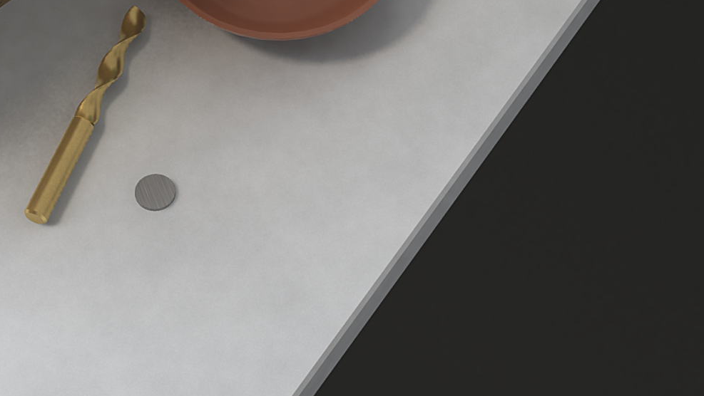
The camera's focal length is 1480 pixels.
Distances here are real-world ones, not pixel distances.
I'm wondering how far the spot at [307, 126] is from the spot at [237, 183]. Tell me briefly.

Straight line: 0.044 m.

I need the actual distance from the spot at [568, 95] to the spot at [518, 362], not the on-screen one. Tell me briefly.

0.351 m or so.

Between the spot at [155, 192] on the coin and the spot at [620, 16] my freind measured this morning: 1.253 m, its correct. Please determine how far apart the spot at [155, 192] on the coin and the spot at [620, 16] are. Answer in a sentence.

The answer is 1.253 m.

